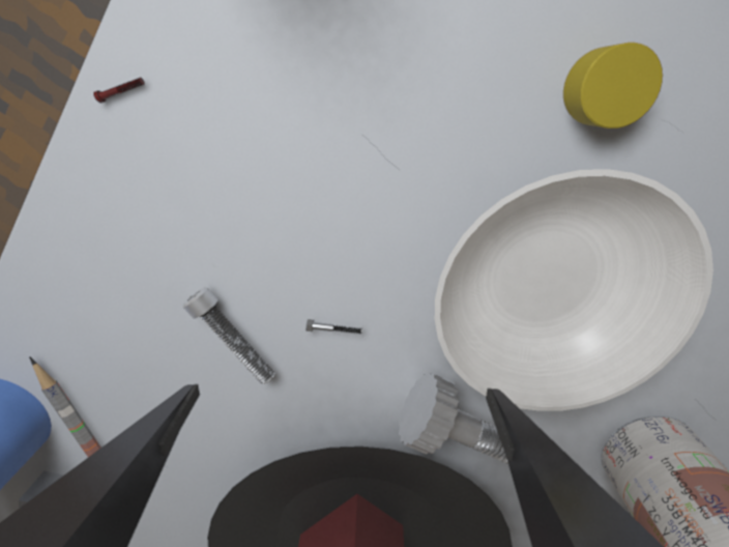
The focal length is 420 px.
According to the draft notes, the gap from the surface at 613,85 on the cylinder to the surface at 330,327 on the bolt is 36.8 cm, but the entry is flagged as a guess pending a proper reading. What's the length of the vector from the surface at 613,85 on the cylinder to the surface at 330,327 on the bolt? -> 19.8 cm
